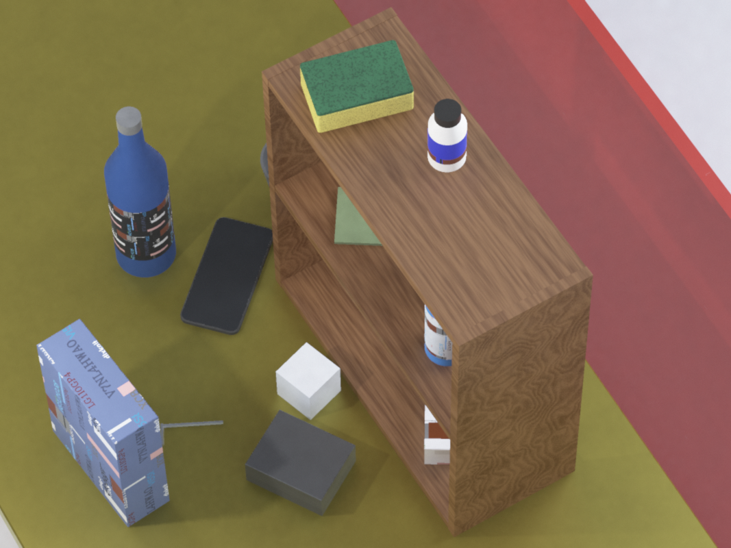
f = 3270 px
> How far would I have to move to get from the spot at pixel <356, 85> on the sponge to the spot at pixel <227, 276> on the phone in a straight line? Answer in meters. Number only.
0.51
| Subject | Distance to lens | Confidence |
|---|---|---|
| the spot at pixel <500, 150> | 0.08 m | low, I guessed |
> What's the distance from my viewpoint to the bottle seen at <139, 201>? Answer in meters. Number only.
3.93
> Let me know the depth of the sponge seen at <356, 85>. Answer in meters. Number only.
3.63
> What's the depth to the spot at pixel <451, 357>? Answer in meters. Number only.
3.73
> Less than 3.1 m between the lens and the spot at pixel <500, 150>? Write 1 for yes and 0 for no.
0
